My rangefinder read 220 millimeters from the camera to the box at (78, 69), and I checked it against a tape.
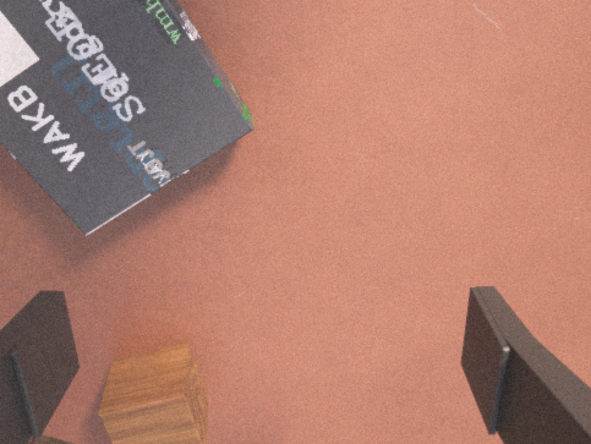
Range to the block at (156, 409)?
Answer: 277 millimeters.
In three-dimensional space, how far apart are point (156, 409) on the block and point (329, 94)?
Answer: 171 millimeters.
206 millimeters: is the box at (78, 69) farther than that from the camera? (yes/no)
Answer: Yes.
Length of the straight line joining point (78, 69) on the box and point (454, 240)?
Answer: 199 millimeters.
